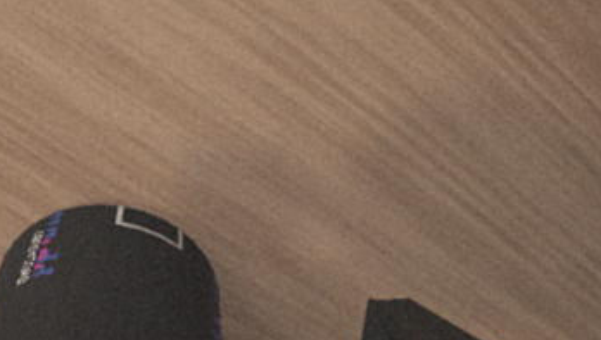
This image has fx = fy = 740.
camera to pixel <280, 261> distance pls 23.9cm
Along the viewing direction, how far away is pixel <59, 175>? 21.6cm
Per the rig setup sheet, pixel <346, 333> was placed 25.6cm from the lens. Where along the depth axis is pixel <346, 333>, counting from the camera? 25.6cm
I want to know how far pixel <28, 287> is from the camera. 17.8cm
